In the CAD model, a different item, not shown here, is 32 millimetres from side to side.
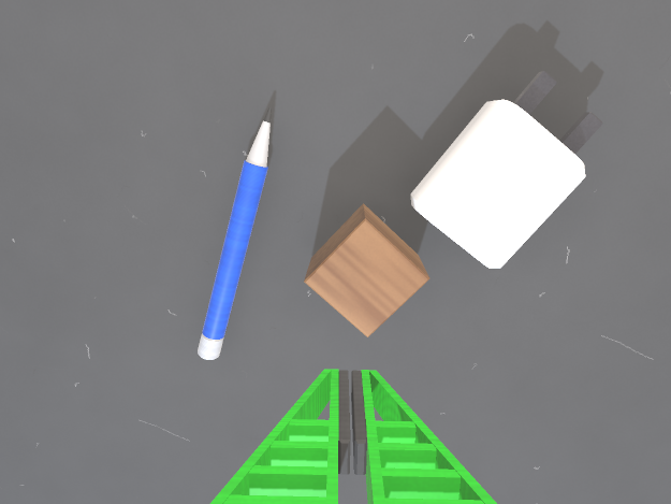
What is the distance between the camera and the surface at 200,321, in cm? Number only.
19.9
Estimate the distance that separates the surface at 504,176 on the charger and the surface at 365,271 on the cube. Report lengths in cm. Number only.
5.7
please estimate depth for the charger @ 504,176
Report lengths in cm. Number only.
15.1
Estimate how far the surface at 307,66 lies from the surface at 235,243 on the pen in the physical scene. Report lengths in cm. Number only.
7.3
